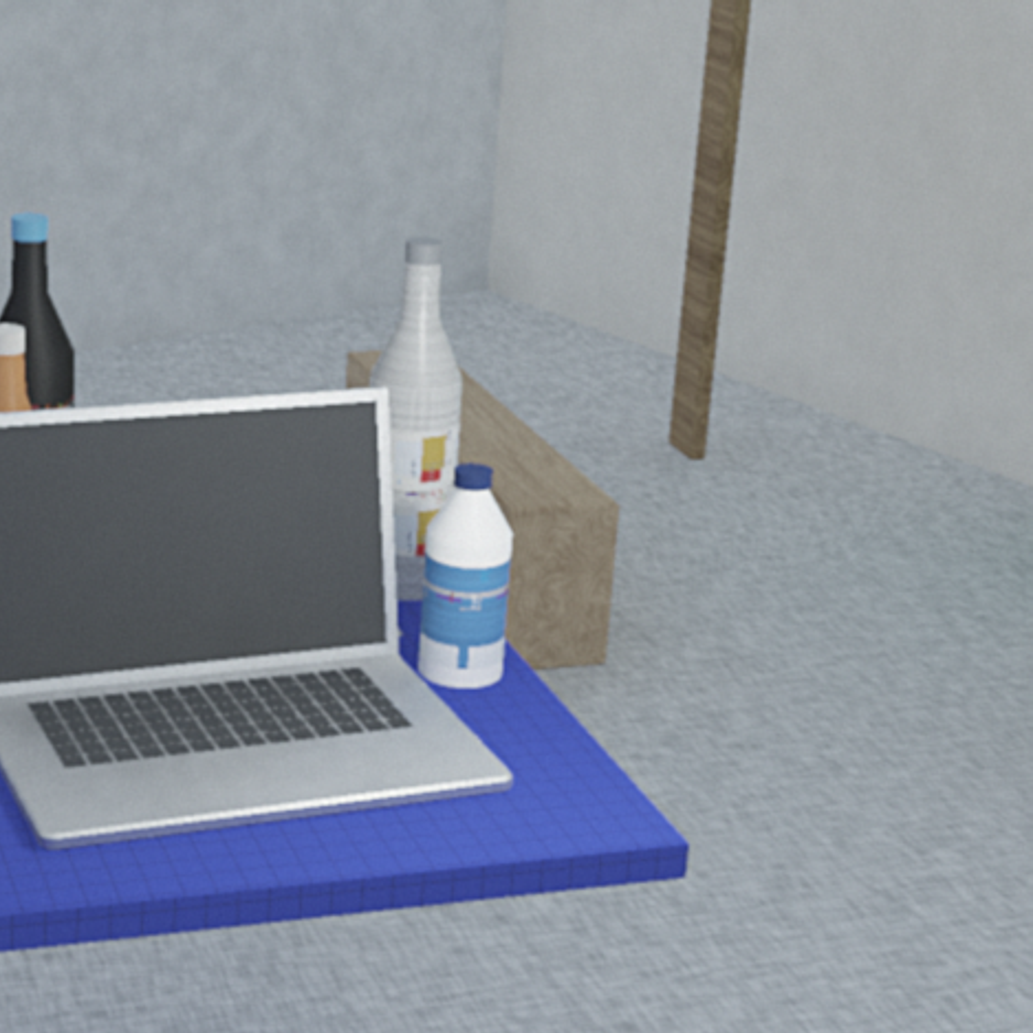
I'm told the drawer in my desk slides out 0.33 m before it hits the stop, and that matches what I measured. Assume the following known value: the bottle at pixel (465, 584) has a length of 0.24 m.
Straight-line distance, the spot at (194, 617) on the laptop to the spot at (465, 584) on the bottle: 0.29 m.
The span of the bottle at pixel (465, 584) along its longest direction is 0.24 m.
